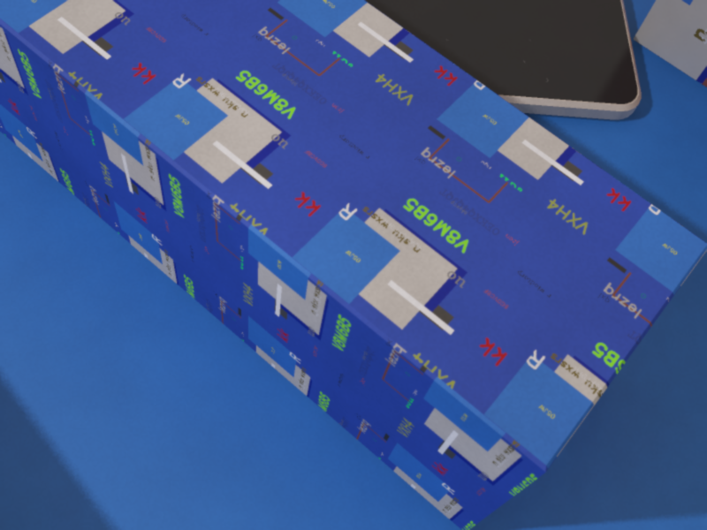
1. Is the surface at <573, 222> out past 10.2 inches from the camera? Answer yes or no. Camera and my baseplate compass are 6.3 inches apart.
no
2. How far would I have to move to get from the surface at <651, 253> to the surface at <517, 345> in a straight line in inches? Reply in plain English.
My estimate is 1.7 inches.
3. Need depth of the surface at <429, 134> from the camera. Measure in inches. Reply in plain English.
The surface at <429, 134> sits about 8 inches away.
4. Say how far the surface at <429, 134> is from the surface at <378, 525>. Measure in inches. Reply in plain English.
approx 4.3 inches
